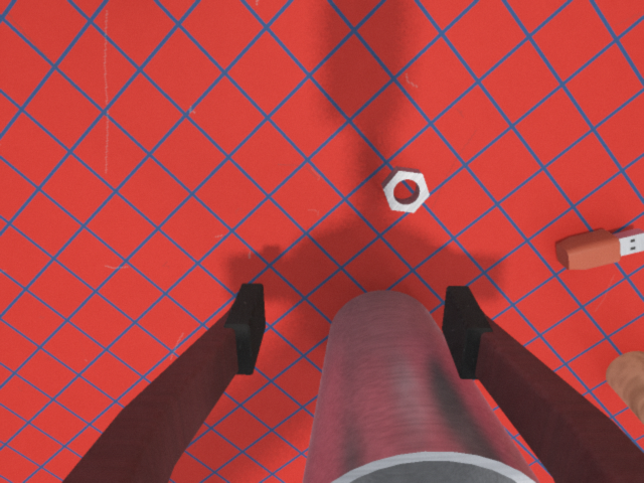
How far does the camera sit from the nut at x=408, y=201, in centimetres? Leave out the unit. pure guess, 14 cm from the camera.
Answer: 18.1
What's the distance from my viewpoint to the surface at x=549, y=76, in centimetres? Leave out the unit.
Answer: 16.7
